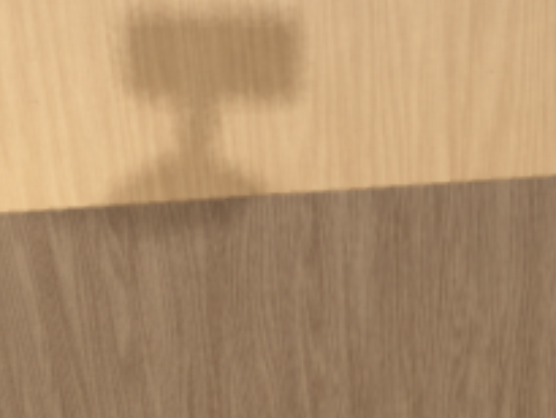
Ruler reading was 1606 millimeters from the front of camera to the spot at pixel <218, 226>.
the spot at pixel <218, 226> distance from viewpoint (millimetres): 1606
